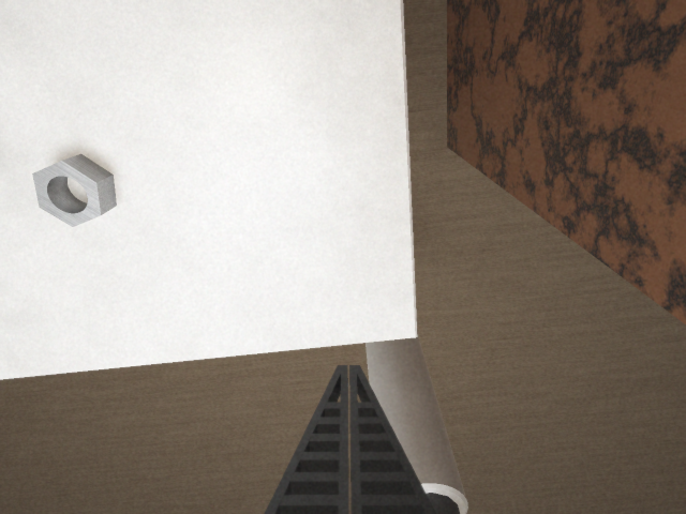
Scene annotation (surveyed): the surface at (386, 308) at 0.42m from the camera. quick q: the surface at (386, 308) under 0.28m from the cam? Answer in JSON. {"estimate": false}
